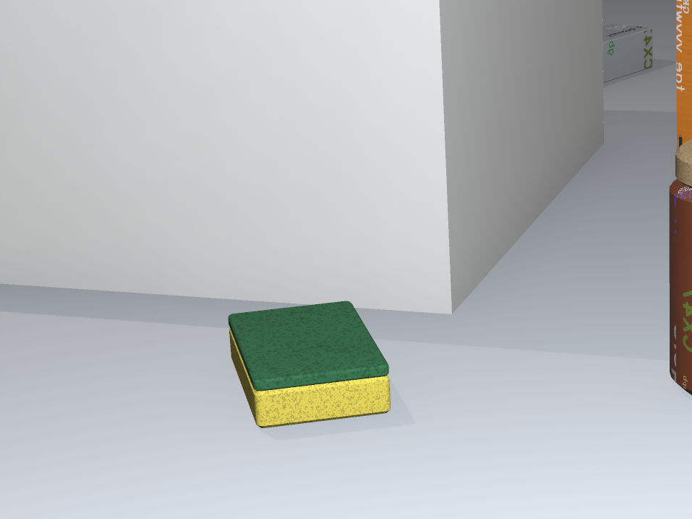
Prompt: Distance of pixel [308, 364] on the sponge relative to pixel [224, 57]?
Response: 0.226 meters

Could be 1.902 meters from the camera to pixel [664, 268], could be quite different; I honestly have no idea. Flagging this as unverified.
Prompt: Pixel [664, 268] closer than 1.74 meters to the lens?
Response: Yes

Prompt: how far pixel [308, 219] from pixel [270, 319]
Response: 0.103 meters

